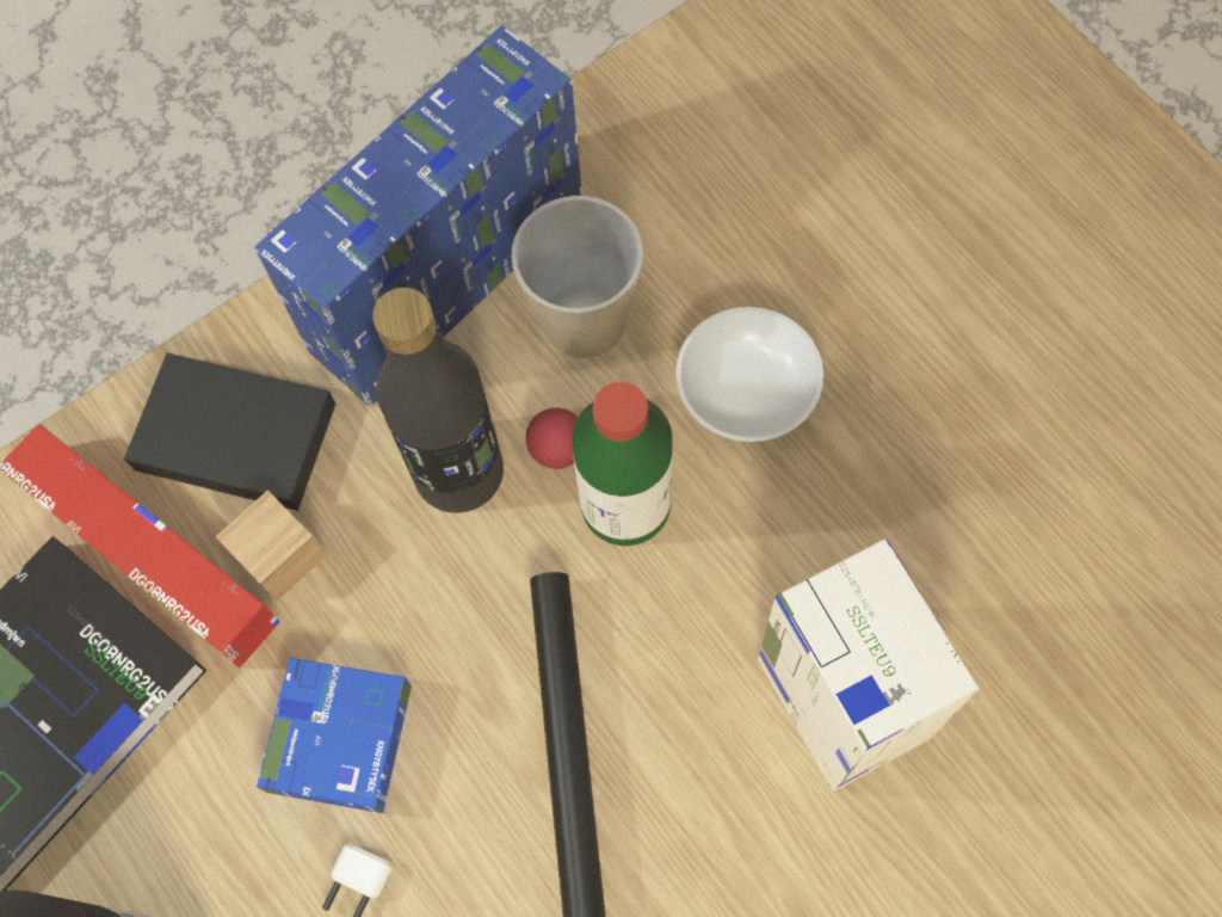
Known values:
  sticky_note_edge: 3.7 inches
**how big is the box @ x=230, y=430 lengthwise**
4.7 inches.

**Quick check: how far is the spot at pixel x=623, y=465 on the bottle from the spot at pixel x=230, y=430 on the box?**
11.2 inches.

